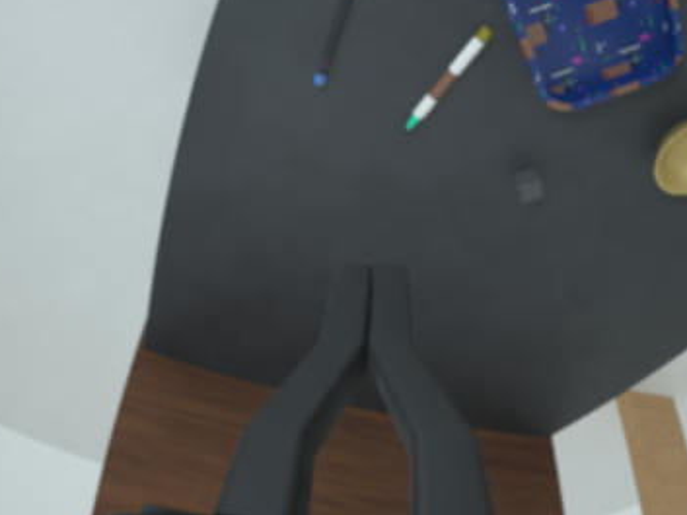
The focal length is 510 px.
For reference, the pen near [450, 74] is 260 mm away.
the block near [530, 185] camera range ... 304 mm
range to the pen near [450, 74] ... 260 mm
